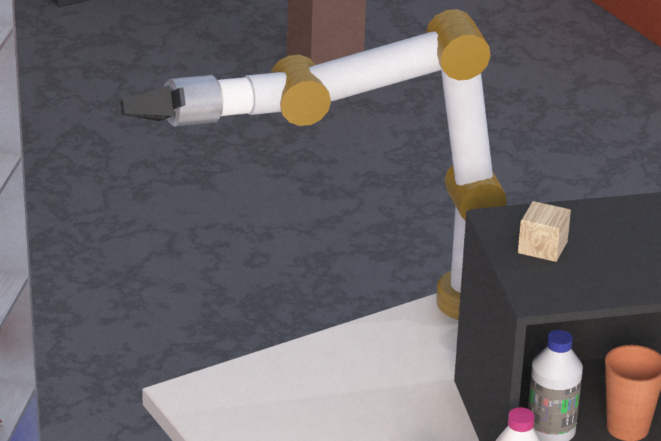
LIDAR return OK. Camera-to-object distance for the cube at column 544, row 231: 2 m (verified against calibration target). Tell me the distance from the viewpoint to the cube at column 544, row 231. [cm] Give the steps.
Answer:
Distance = 200.0 cm, as given
There's nothing to calculate: the depth is 200.0 cm.
